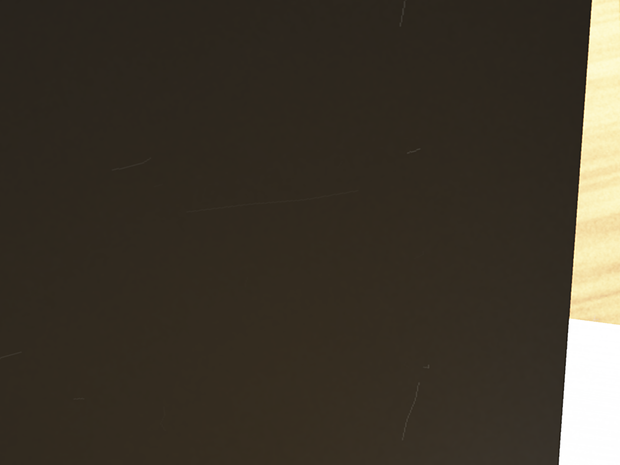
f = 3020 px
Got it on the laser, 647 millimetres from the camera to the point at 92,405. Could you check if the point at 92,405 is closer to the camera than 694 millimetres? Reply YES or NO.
YES

